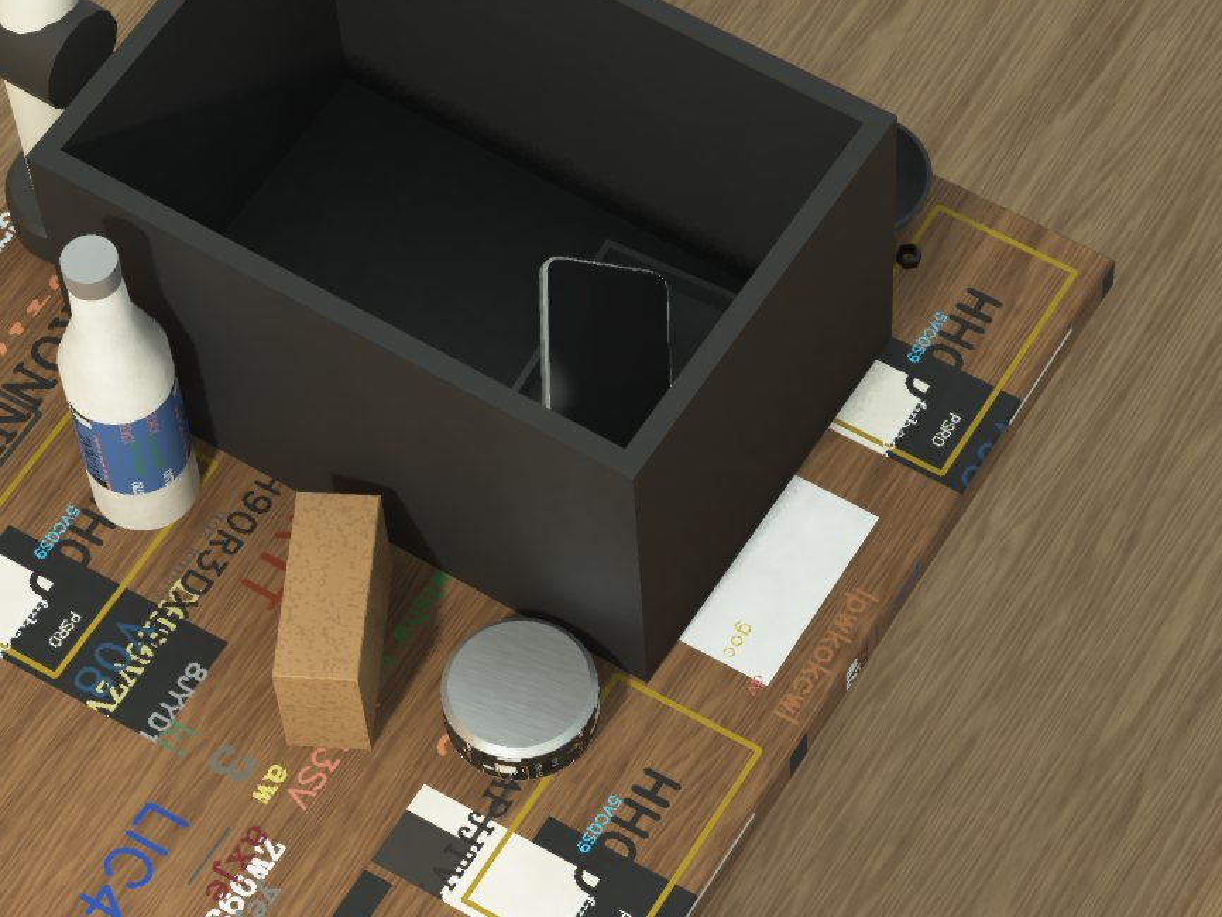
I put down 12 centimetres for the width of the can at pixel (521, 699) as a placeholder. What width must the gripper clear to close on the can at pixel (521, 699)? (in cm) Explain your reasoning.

Depth ≈ 237.8 cm
Opposite edges: (443, 706), (598, 691)
Size in pixels = √((598 − 443)² + (706 − 691)²) = 156 px
Focal length ≈ 4450 px
Physical size = depth × size in pixels ÷ focal length = 237.8 × 156 ÷ 4450 = 8.3 cm
